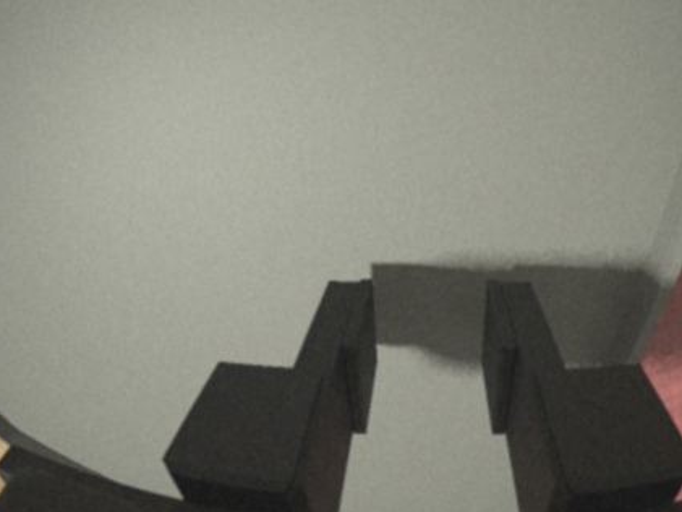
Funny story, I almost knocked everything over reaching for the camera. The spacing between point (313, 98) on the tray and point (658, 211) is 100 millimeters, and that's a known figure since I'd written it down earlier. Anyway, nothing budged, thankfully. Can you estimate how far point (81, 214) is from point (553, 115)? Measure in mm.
152 millimeters

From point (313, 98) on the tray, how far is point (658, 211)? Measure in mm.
100 millimeters

